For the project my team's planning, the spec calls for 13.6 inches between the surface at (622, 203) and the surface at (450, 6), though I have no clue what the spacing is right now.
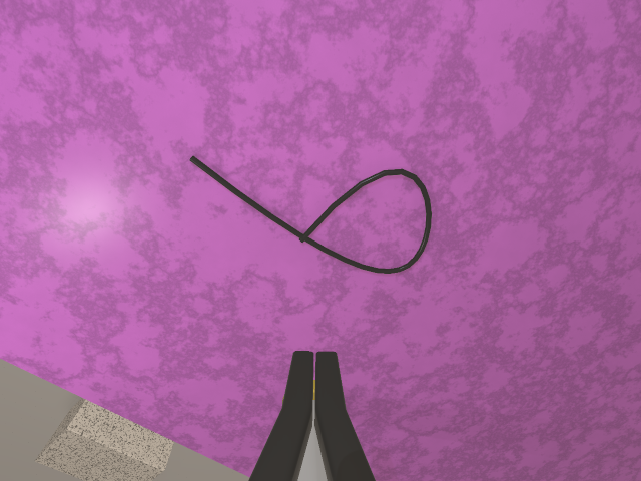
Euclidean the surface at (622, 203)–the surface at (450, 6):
12.9 inches.
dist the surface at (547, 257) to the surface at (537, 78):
8.9 inches.
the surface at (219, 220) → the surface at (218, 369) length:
9.1 inches.
